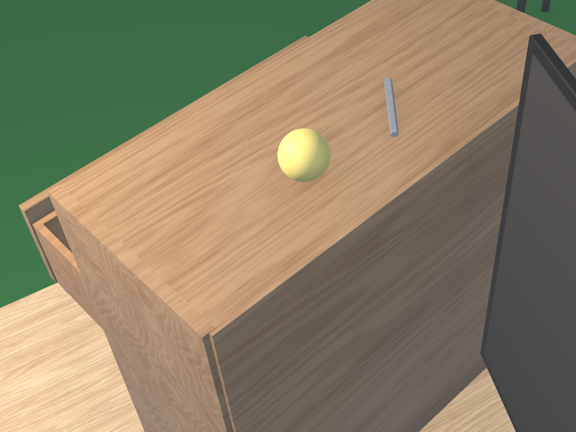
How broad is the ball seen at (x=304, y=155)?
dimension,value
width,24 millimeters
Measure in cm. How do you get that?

Physical size ≈ 2.4 cm (from the question)
No estimate is needed, so the answer is 2.4 cm.
